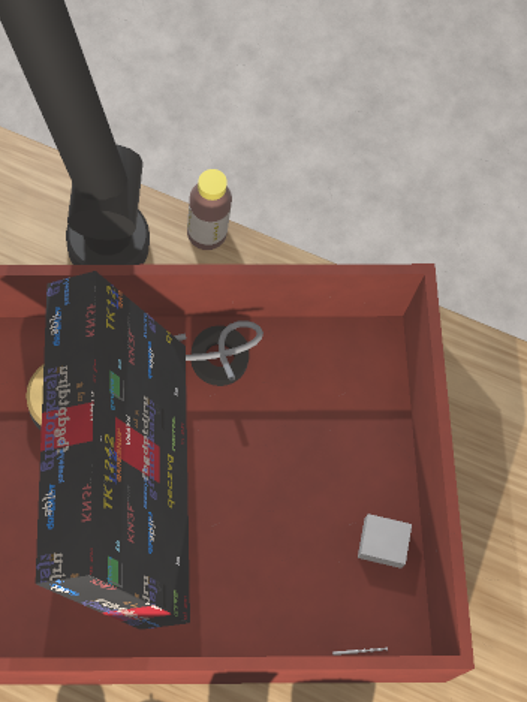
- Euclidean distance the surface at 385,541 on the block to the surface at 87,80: 55.6 centimeters.
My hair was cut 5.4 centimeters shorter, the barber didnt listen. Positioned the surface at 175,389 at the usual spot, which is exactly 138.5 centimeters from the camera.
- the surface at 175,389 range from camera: 138.5 centimeters.
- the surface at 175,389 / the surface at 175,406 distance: 1.9 centimeters.
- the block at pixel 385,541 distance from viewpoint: 139.2 centimeters.
